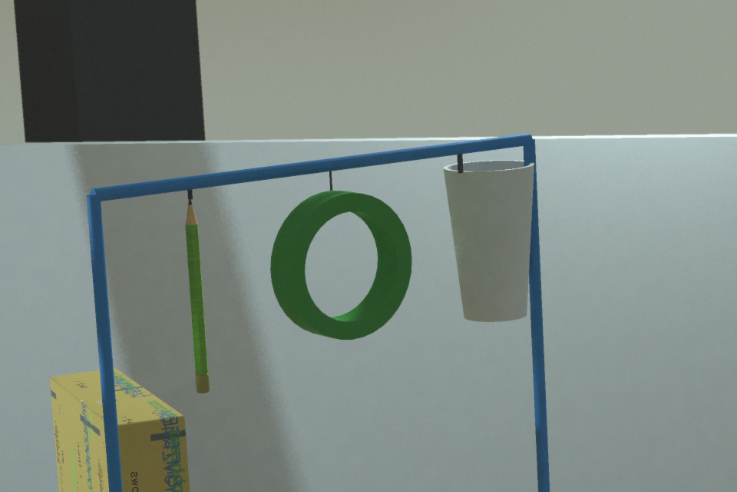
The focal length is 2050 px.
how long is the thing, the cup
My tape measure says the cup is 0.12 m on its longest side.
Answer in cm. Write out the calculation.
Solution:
Real size = 12.0 cm (from the question)
So the length is 12.0 cm.
